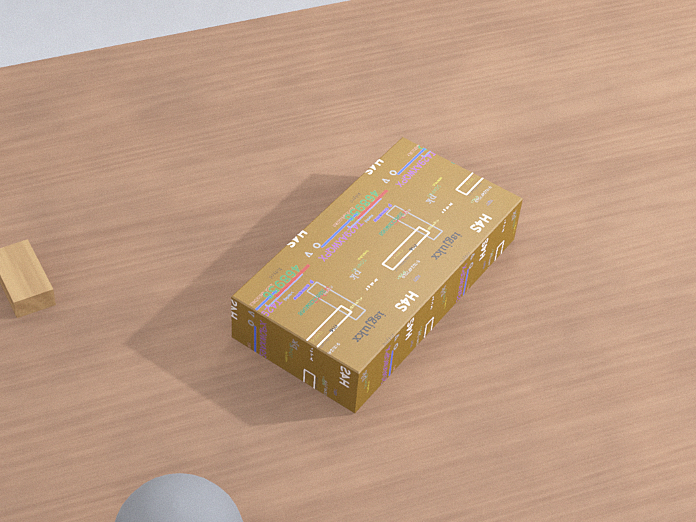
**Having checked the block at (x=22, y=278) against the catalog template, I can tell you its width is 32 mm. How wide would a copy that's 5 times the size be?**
160 mm.

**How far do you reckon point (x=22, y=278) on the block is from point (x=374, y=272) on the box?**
254 mm.

